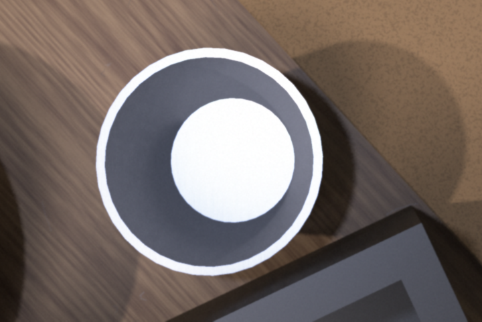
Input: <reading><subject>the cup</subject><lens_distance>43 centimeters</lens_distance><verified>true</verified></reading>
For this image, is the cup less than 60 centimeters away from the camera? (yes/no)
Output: Yes
